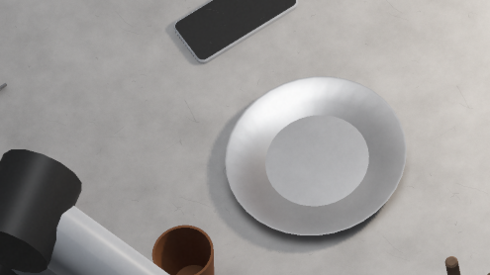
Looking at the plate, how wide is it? Just about 0.22 m.
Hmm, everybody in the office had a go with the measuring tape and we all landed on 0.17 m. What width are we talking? The answer is 0.17 m.
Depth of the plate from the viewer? The camera is 3.52 m from the plate.
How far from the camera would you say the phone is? The camera is 3.59 m from the phone.
